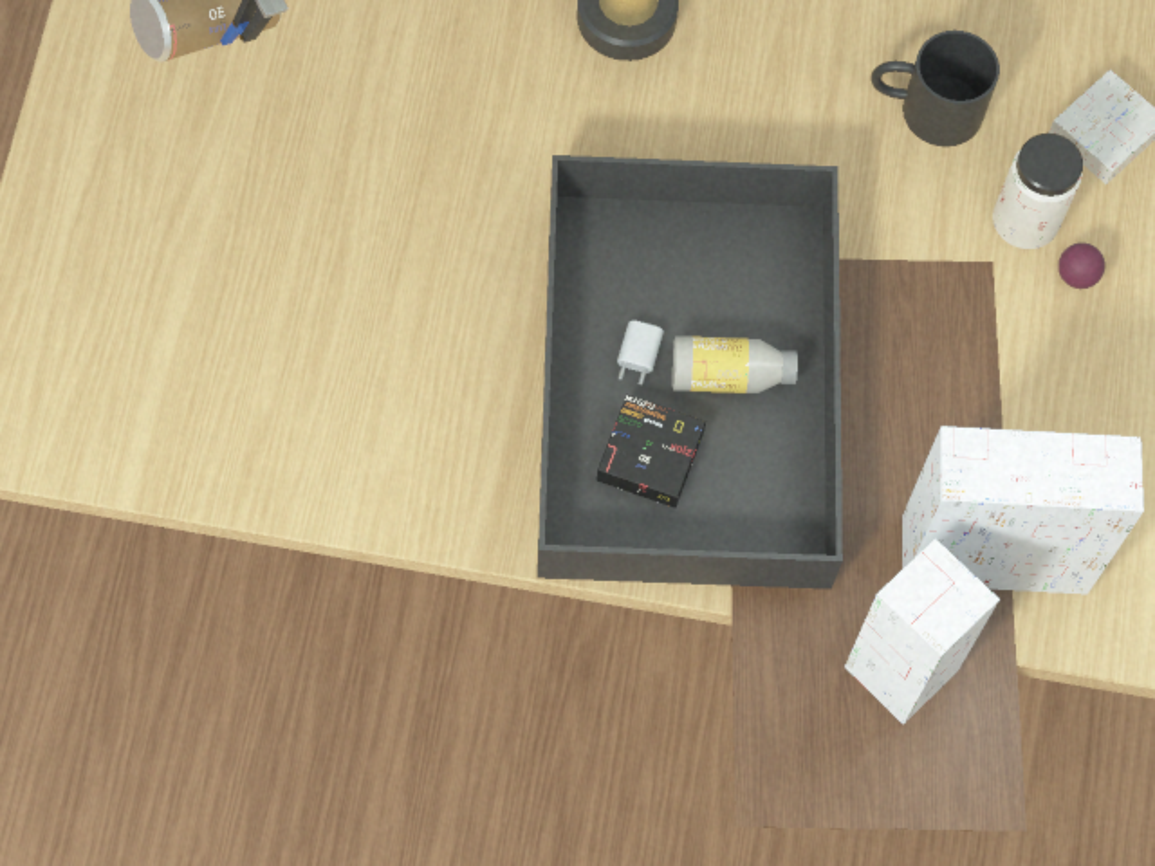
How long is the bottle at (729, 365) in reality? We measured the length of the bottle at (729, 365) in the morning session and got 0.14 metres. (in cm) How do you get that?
Real size ~ 14.0 cm (from the question)
Answer: 14.0 cm
